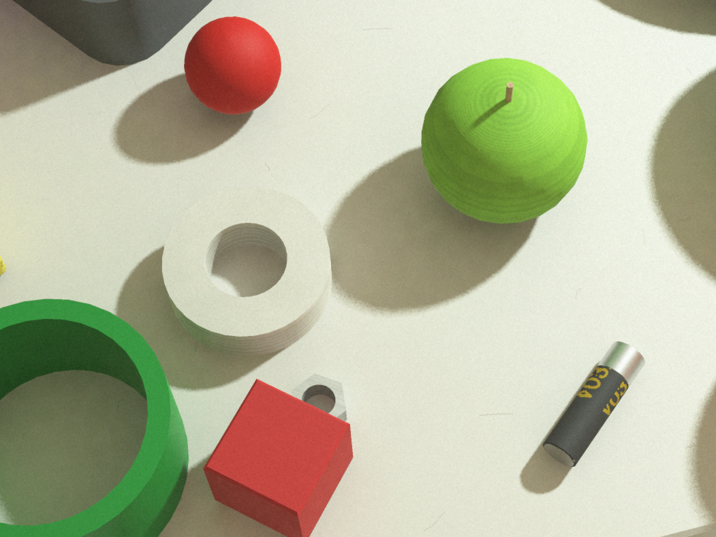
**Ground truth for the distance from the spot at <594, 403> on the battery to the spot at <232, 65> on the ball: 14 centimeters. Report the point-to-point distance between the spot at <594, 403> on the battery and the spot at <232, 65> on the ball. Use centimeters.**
14

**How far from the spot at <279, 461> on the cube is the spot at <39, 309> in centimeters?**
7.4

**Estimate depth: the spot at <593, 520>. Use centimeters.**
39.3

